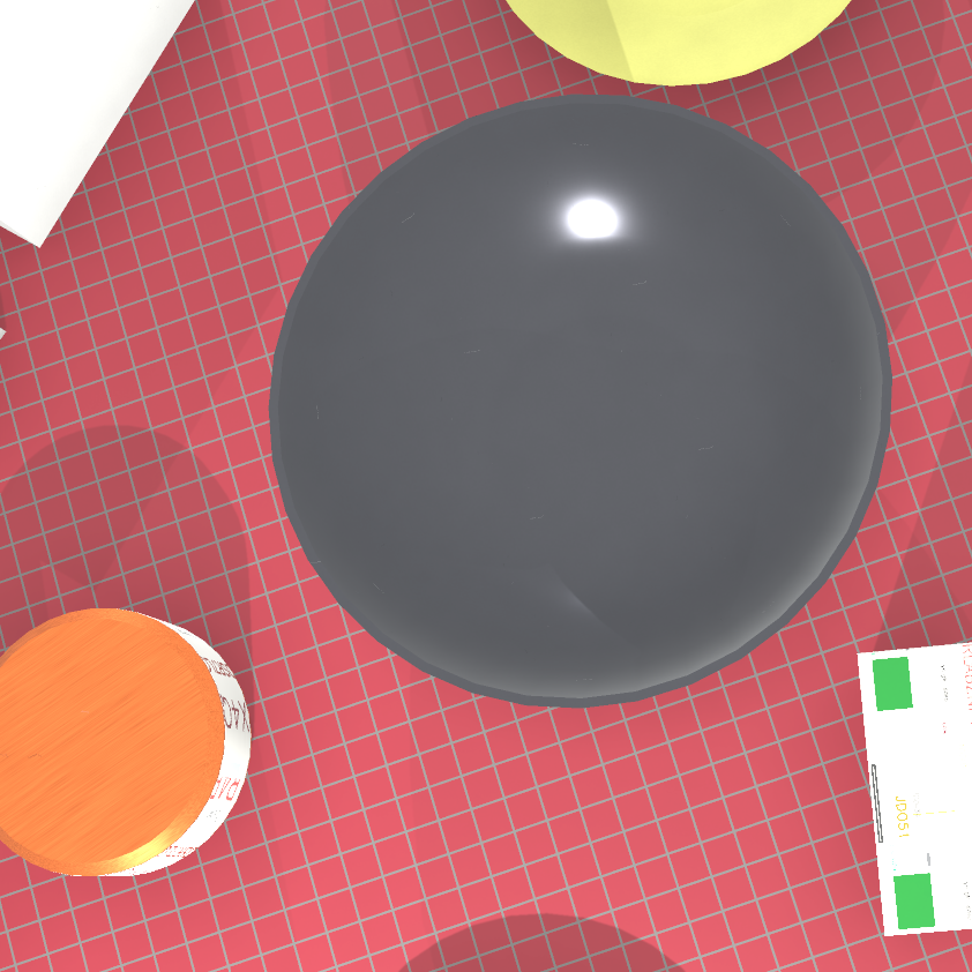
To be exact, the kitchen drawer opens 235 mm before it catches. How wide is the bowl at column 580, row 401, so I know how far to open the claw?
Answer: It measures about 193 mm.
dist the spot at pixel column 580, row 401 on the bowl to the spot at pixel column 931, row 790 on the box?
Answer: I get 189 mm.
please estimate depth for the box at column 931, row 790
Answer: It's about 586 mm away.
